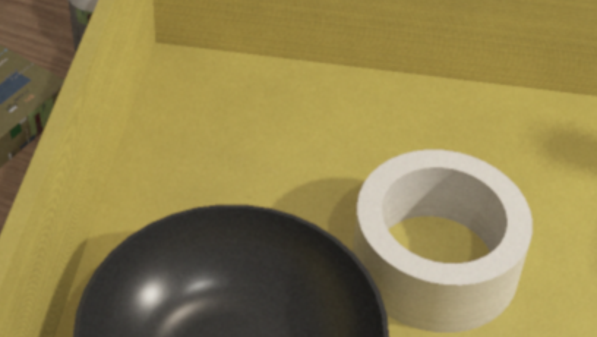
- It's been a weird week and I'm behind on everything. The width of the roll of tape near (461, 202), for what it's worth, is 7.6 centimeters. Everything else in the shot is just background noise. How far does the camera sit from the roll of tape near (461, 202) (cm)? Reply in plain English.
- The camera is 54.9 cm from the roll of tape near (461, 202).
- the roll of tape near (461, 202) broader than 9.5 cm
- No.
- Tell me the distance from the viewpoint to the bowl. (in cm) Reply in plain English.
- That's 51.1 cm.
